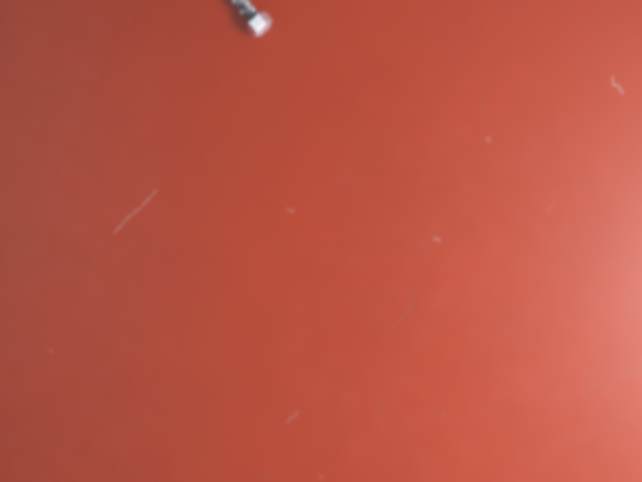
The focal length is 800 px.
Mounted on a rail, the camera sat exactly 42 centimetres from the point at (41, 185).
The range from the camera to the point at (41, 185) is 42 centimetres.
